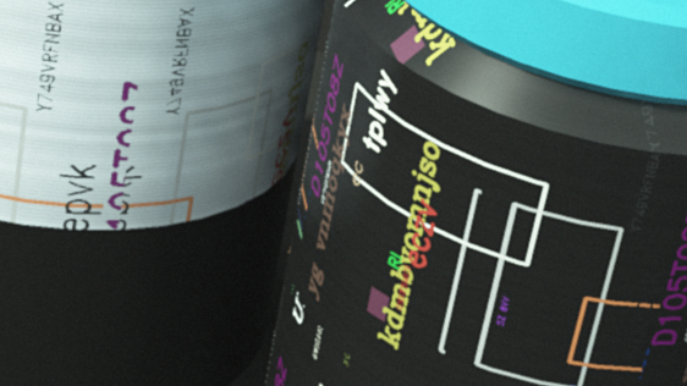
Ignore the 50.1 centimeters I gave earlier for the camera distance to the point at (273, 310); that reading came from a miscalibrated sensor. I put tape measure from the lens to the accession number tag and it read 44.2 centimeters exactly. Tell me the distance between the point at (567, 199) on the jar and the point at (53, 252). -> Roughly 9 centimeters.
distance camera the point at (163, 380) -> Roughly 37.1 centimeters.
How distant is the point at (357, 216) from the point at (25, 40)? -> Roughly 5.8 centimeters.
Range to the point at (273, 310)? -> Roughly 41.1 centimeters.
